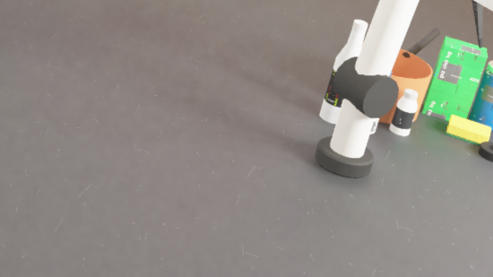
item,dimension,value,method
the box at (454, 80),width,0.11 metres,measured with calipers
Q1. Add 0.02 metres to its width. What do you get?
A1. 0.13 metres.

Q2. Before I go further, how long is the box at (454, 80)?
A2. 0.19 metres.

